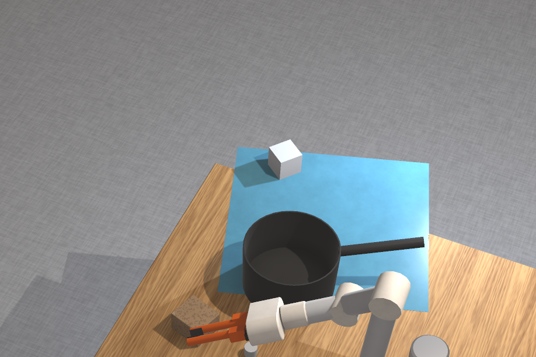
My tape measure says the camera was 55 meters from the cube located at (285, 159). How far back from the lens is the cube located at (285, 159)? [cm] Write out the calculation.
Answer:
55 meters can't be right, so I'll go by the picture.
Physical size ~ 7.8 cm
Opposite edges: (269, 165), (300, 153)
Apparent size = sqrt((300 - 269)**2 + (165 - 153)**2) = 33 px
Focal length ~ 1250 px
Depth = focal length * physical size / apparent size = 1250 * 7.8 / 33 = 295.5 cm
